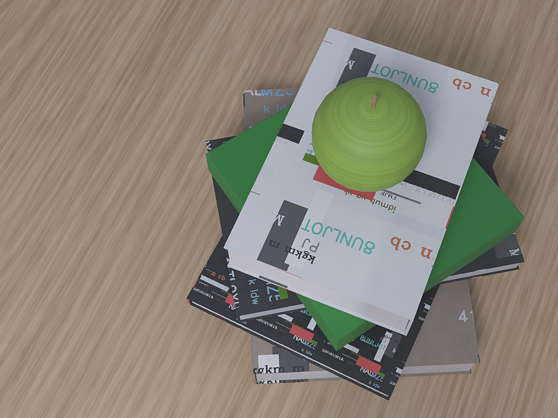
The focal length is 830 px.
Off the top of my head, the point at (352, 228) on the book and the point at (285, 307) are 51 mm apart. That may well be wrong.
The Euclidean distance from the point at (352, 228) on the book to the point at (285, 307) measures 82 mm.
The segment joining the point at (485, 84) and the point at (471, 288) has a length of 162 mm.
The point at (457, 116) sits 561 mm from the camera.
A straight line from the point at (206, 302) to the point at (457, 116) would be 218 mm long.
